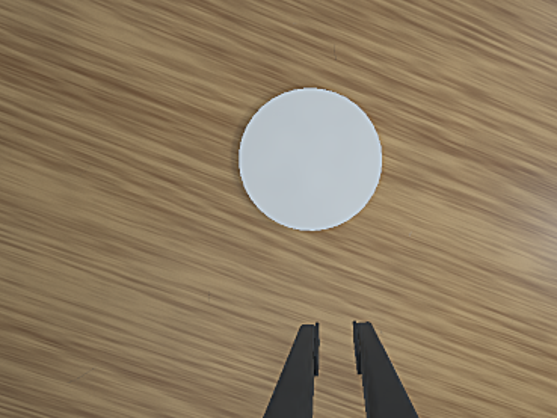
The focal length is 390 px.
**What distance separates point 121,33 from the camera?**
Approximately 0.23m.

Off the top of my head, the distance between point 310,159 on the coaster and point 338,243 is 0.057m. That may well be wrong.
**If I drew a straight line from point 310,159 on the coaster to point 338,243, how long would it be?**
Approximately 0.056m.

